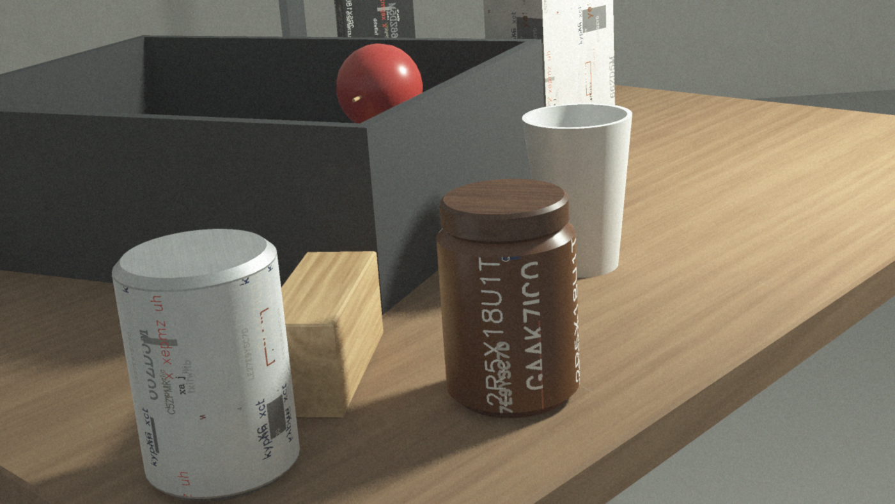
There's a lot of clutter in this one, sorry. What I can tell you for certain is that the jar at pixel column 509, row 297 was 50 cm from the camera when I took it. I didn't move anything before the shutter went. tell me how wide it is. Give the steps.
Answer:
Depth ~ 50.0 cm (given)
Edges: (440, 303), (577, 293)
Apparent span = sqrt((577 - 440)**2 + (303 - 293)**2) = 137 px
Focal length ~ 1200 px
True span = depth * apparent span / focal length = 50.0 * 137 / 1200 = 5.7 cm
